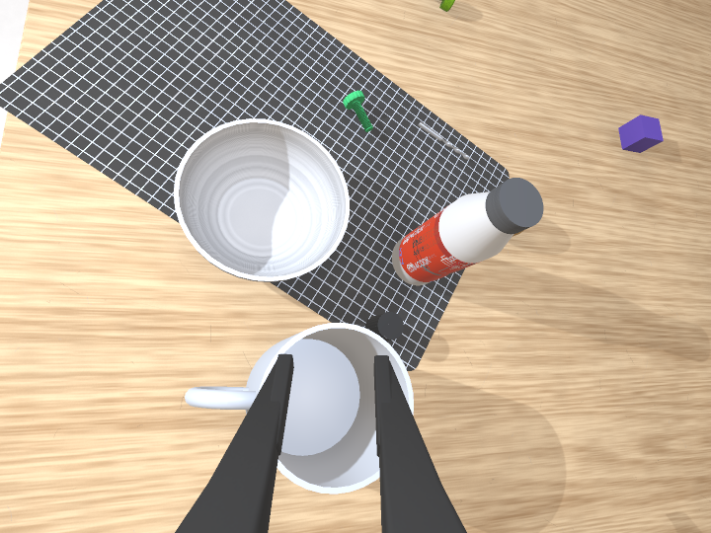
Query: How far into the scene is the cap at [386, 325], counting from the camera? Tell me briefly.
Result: Somewhere near 31 cm.
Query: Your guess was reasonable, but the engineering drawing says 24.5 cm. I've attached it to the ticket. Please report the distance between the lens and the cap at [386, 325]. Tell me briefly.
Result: 24.5 cm from the camera.
